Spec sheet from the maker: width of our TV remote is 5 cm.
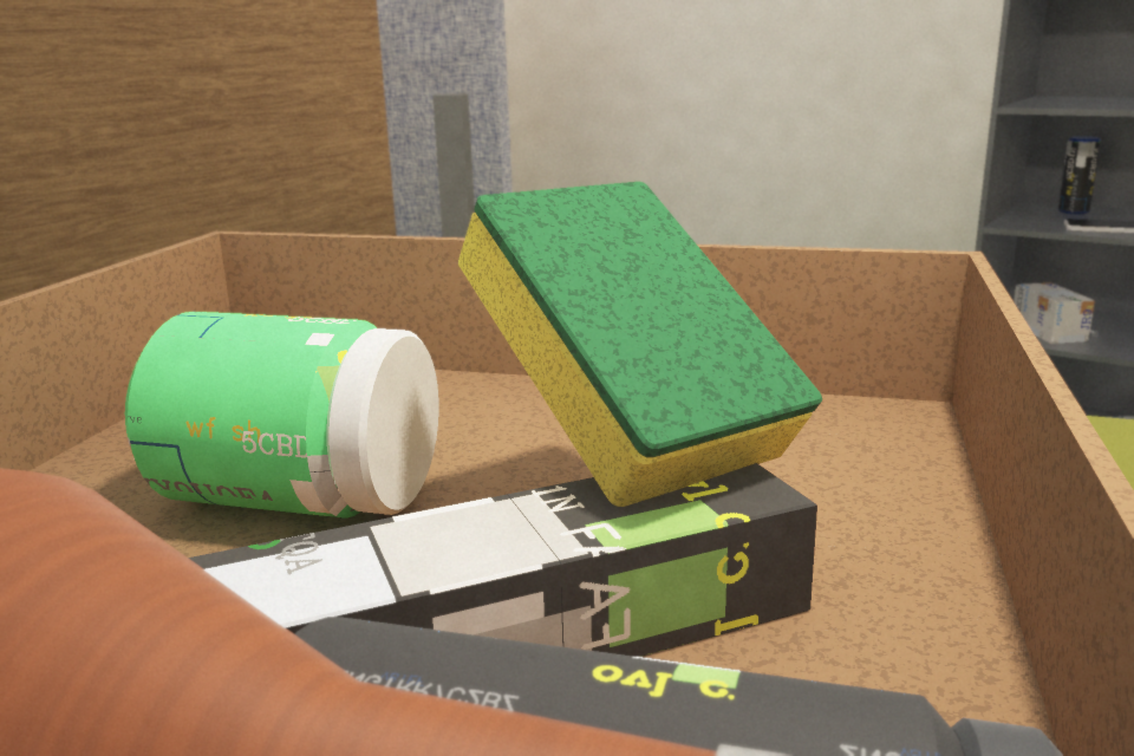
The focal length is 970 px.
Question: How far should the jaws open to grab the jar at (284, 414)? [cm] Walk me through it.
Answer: Distance from the camera ≈ 35.2 cm
Endpoints: (271, 509), (291, 317)
Size in the image = √((291 − 271)² + (509 − 317)²) = 193 px
Real size = distance from the camera × size in the image ÷ focal length = 35.2 × 193 ÷ 970 = 7.0 cm
